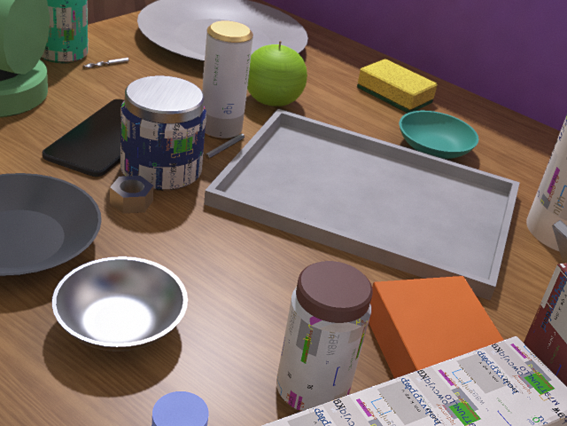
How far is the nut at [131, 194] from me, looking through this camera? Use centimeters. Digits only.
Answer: 79.5
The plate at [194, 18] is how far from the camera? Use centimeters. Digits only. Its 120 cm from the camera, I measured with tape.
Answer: 120
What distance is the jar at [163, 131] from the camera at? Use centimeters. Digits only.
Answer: 77.5
